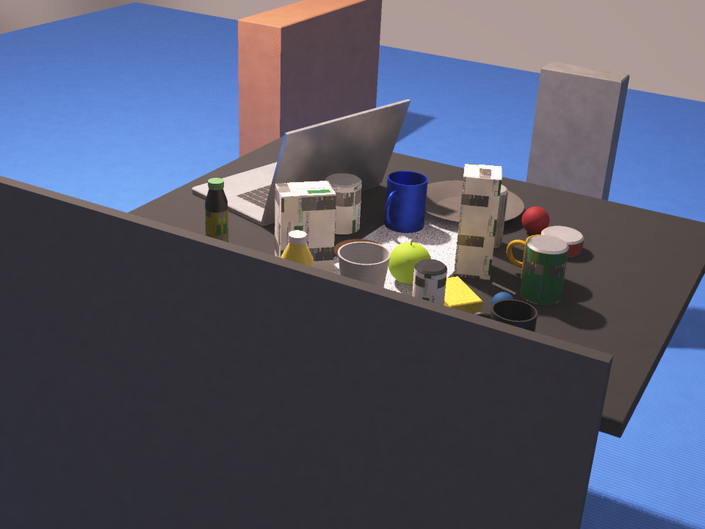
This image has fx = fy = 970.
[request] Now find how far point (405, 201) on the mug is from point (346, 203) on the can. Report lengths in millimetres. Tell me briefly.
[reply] approx 122 mm
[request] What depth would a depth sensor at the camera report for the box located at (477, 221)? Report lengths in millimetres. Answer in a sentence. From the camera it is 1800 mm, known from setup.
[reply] It's 1800 mm away.
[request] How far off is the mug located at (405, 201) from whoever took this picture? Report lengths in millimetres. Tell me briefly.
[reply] Depth: 1996 mm.
